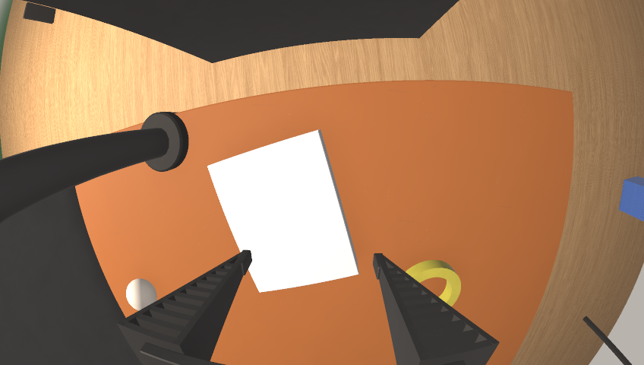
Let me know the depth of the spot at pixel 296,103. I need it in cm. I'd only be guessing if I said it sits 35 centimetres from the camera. 31.1 centimetres
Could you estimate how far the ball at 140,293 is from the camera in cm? 35.1 centimetres
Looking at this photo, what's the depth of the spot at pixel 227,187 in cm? 29.8 centimetres
